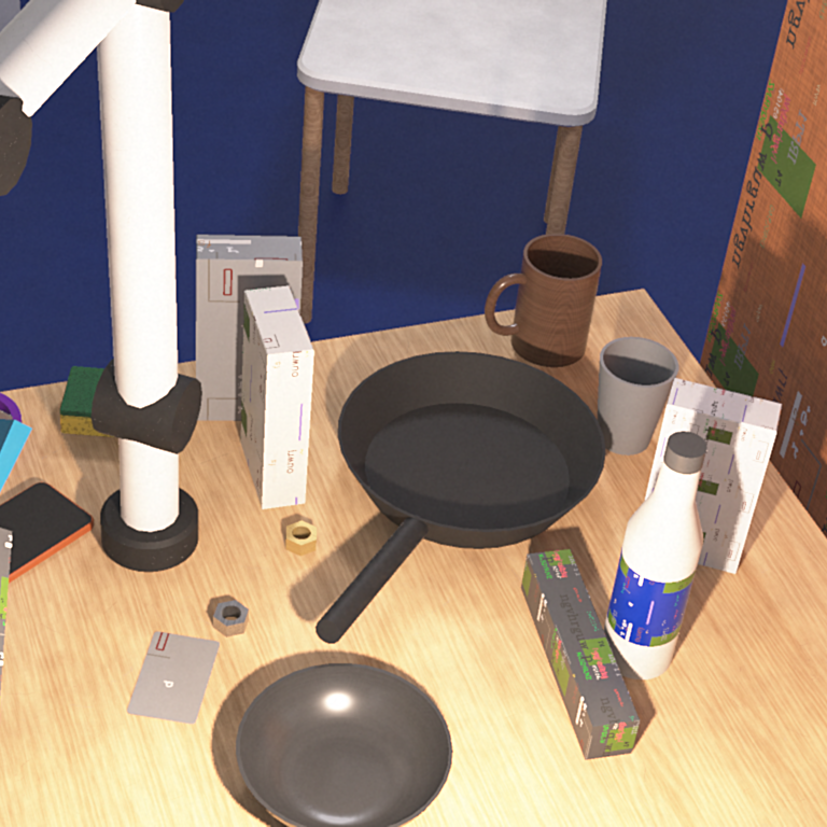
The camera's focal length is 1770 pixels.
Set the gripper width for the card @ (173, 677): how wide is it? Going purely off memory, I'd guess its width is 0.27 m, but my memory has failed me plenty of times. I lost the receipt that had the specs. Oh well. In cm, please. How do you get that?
Distance ≈ 139.1 cm
Opposite edges: (142, 667), (206, 687)
Apparent size = √((206 − 142)² + (687 − 667)²) = 67 px
True size = distance × apparent size ÷ focal length = 139.1 × 67 ÷ 1770 = 5.3 cm
